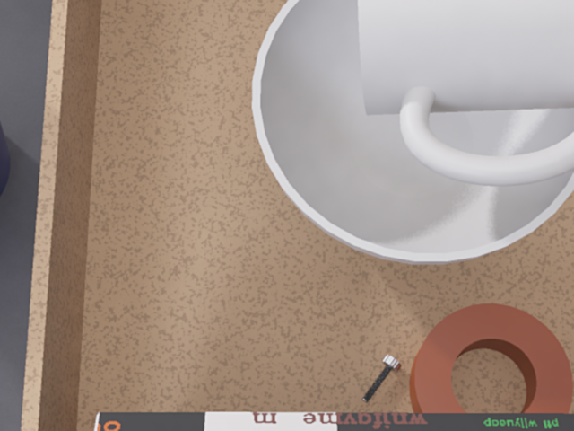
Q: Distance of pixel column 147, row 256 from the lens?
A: It's 465 mm away.
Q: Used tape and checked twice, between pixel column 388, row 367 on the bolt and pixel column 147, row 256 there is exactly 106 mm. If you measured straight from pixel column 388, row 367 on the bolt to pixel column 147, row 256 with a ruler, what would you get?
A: It comes to 106 mm.
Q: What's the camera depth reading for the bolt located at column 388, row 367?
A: It's 447 mm away.
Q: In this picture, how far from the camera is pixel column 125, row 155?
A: It's 479 mm away.
